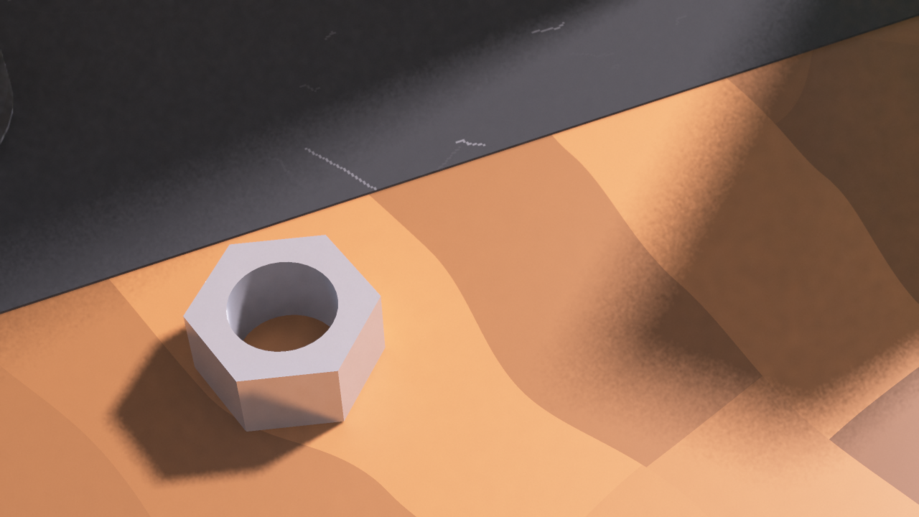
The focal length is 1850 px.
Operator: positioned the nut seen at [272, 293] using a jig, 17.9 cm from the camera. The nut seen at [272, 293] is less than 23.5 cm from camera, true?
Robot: Yes.
